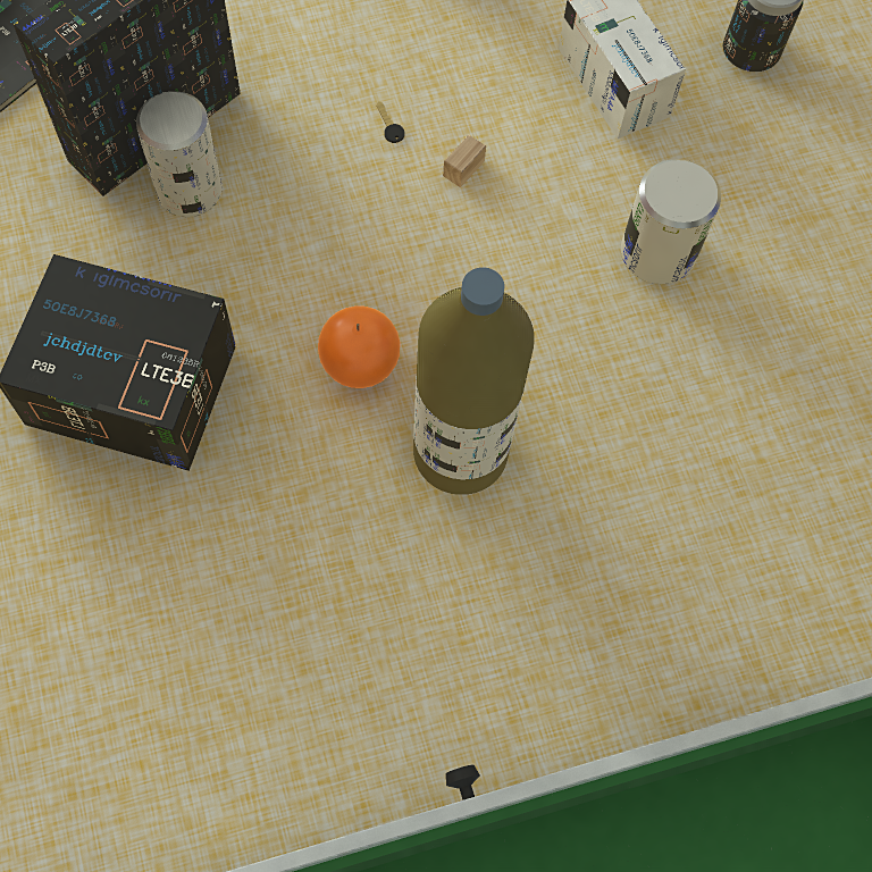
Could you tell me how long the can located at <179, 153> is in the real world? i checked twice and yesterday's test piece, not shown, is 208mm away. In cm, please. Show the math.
Depth: about 123.8 cm
Edges: (164, 92), (195, 214)
Size in the image = sqrt((195 - 164)^2 + (214 - 92)^2) = 126 px
Focal length: about 1290 px
True size = depth * size in the image / focal length = 123.8 * 126 / 1290 = 12.1 cm
